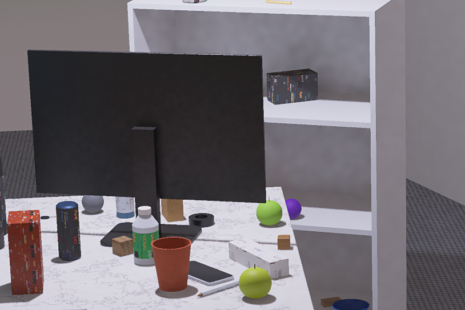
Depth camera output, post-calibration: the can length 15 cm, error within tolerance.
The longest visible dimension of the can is 15 cm.
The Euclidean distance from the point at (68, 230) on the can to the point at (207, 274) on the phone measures 38 cm.
